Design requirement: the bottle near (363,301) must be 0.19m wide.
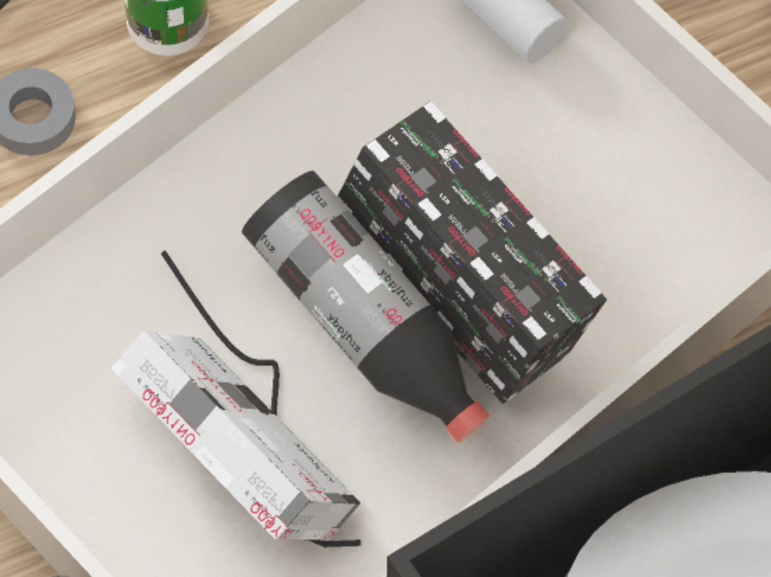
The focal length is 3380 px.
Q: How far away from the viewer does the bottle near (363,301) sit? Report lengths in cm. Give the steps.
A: Real size ≈ 6.7 cm
Edge pixels: (337, 344), (410, 282)
Size in the image = sqrt((410 - 337)^2 + (344 - 282)^2) = 96 px
Distance from the camera = focal length * real size / size in the image = 3380 * 6.7 / 96 = 235.9 cm
